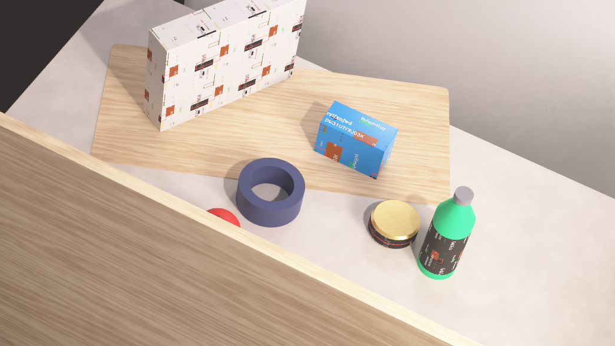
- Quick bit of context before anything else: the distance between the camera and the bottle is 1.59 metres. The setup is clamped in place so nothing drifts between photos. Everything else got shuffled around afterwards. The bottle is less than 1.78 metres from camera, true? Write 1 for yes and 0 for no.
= 1
